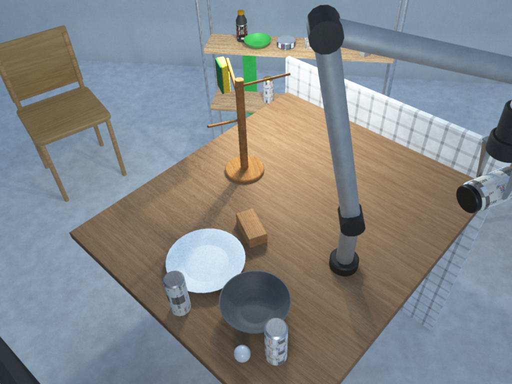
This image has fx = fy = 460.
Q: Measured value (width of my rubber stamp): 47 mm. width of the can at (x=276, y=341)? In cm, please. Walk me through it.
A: Distance from the camera ≈ 102.5 cm
Edges: (264, 341), (287, 341)
Apparent size = 287 - 264 = 23 px
Actual size = distance from the camera · apparent size / focal length = 102.5 · 23 / 460 = 5.1 cm
